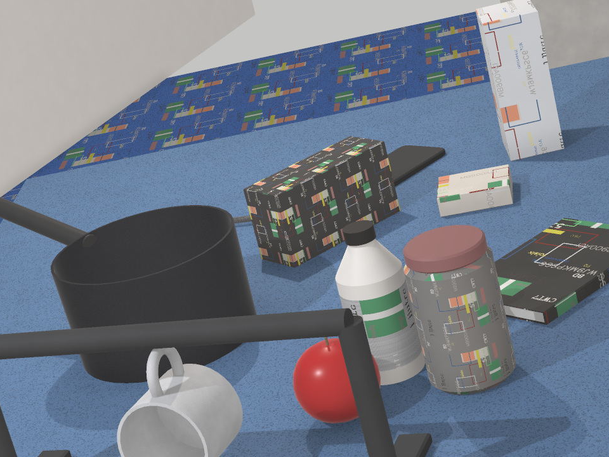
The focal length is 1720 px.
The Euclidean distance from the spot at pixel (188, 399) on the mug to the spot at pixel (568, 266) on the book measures 0.49 m.
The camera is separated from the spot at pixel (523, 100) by 2.11 m.
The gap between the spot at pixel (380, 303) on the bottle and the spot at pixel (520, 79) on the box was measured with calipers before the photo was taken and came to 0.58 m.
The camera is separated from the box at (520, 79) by 2.11 m.
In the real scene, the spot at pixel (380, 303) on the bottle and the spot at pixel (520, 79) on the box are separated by 0.58 m, point to point.
